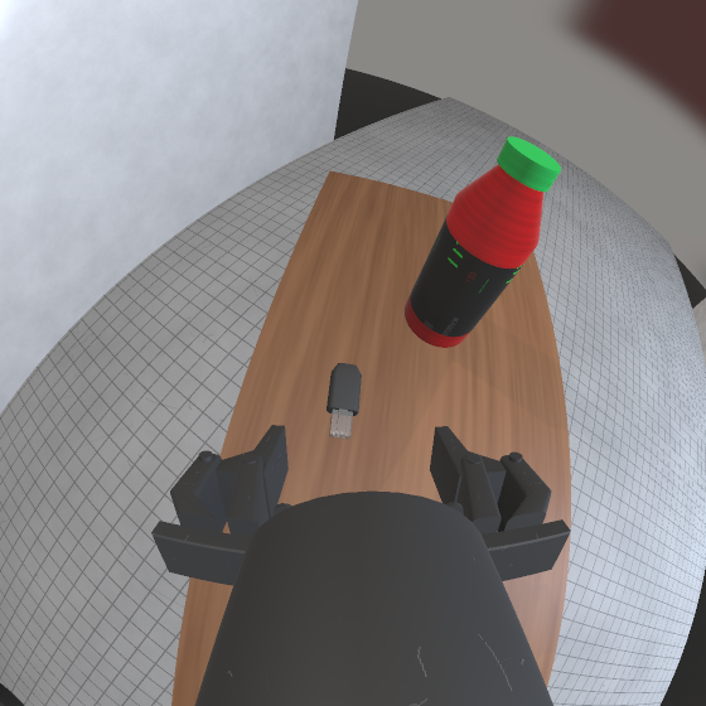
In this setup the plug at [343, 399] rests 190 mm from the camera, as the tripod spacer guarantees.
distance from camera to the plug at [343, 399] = 190 mm
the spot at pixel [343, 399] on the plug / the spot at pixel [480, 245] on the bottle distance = 114 mm
